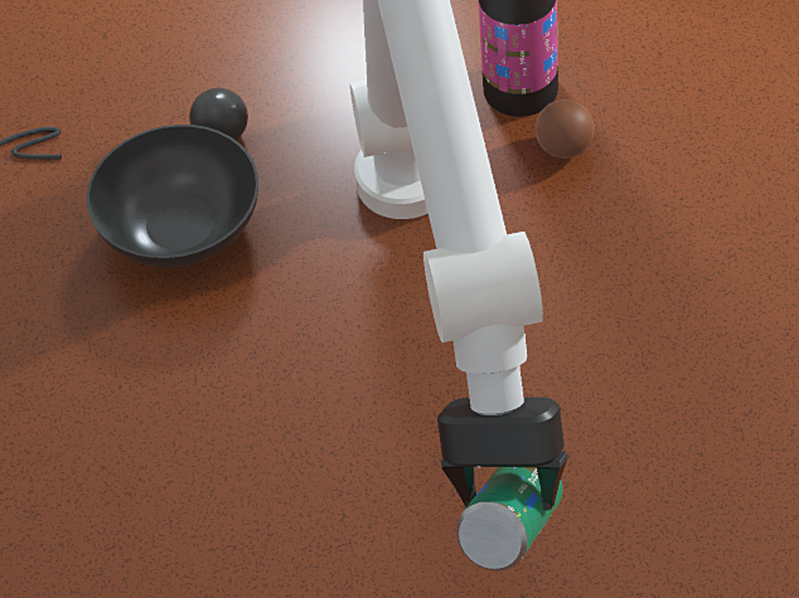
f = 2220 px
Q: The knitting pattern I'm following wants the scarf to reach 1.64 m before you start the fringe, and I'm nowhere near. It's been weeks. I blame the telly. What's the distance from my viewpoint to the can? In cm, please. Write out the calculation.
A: Actual size ≈ 6.5 cm
Endpoints: (476, 494), (537, 535)
Size in the image = √((537 - 476)² + (535 - 494)²) = 73 px
Depth = focal length · actual size / size in the image = 2220 · 6.5 / 73 = 197.7 cm
